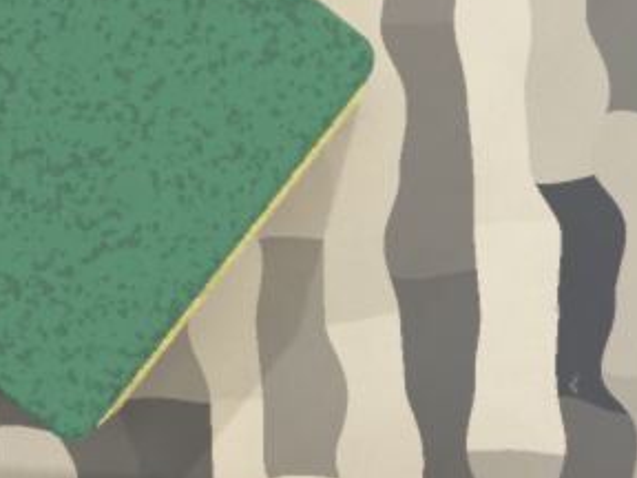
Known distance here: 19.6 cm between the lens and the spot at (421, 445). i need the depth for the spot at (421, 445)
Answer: 19.6 cm.
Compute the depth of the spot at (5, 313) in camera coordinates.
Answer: 16.5 cm.
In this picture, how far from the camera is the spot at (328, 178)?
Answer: 19.6 cm.
